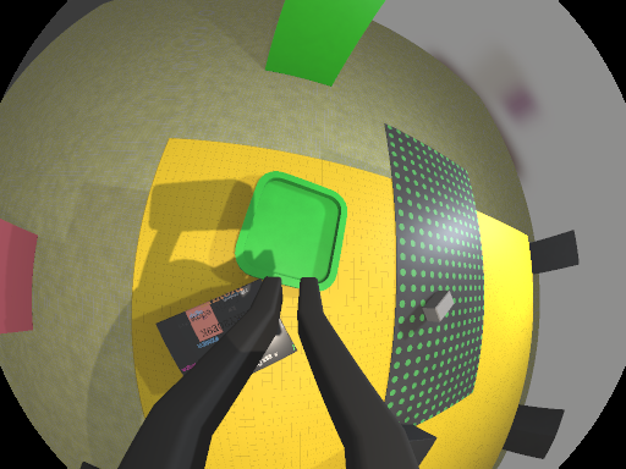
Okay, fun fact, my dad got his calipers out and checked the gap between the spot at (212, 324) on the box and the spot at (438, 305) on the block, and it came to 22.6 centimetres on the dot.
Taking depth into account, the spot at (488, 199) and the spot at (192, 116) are 231.2 centimetres apart.
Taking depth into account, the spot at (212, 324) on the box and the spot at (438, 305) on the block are 22.6 centimetres apart.
